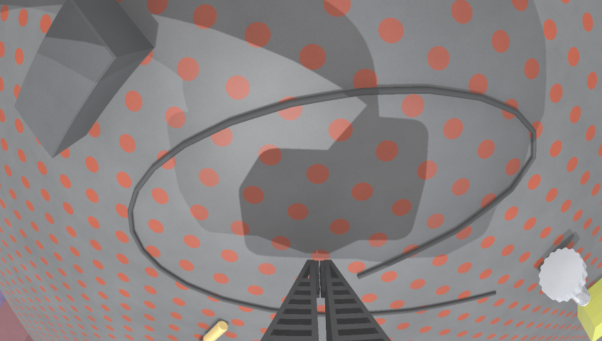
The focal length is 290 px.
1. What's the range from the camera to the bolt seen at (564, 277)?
approx. 13.6 cm
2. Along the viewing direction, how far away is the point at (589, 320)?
approx. 16.7 cm
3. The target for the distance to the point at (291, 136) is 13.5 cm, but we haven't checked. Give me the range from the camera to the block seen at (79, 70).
approx. 8.3 cm
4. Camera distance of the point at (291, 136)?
approx. 12.5 cm
